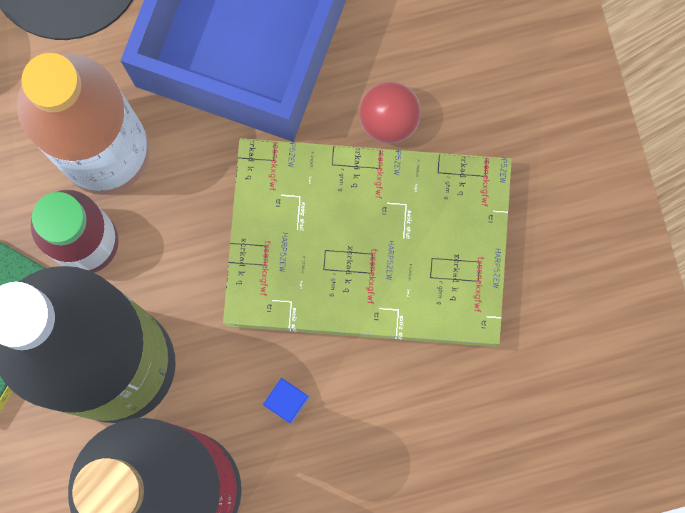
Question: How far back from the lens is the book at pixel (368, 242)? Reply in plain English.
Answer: It's about 1.03 metres away.

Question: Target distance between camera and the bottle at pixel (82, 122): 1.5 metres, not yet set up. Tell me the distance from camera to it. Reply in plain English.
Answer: About 0.91 metres from the camera.

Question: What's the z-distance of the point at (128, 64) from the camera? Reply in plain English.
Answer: Somewhere near 1.004 metres.

